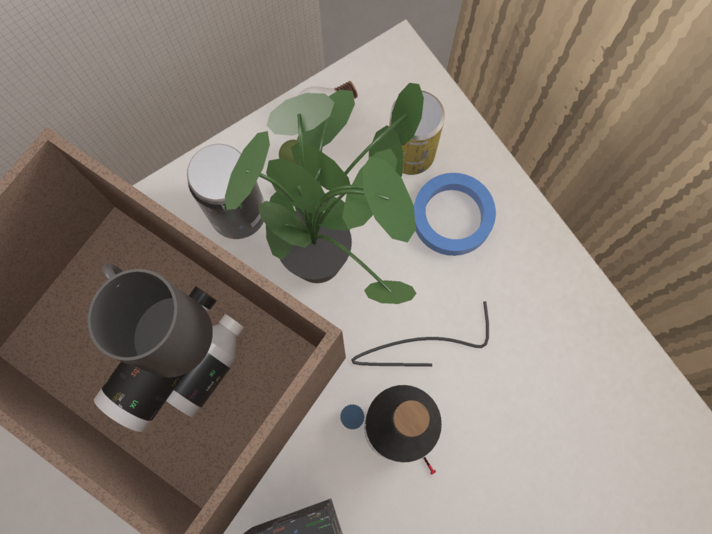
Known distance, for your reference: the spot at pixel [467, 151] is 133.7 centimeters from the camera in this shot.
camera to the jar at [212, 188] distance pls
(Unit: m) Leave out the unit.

1.109

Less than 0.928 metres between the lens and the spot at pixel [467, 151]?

no

